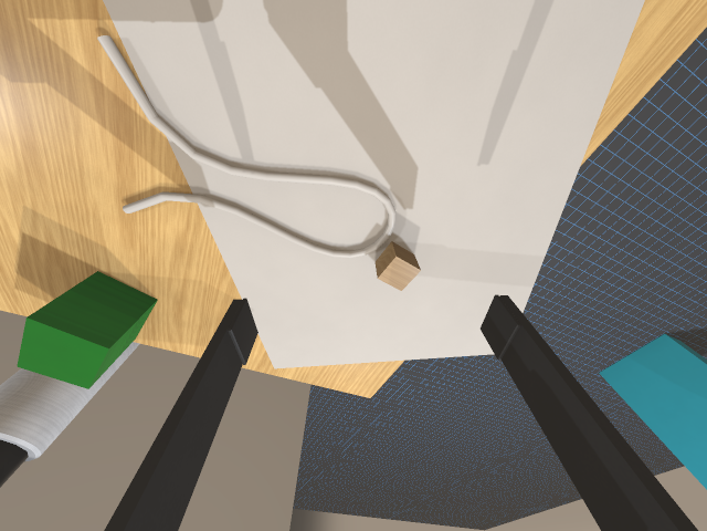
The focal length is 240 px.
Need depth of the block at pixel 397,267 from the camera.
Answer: I'd estimate 14.7 centimetres.
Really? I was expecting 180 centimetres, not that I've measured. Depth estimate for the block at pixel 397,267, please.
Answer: It's roughly 14.7 centimetres from the lens.
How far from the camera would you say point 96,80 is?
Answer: 11.3 centimetres, roughly.
